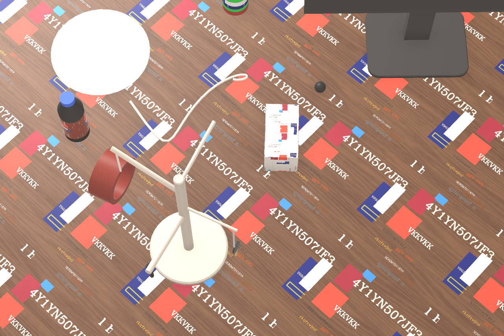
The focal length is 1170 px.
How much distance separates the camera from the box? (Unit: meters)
2.42

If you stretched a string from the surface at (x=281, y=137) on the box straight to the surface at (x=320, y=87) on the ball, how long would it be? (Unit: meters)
0.17

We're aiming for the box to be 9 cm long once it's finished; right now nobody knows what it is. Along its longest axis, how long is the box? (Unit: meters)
0.14

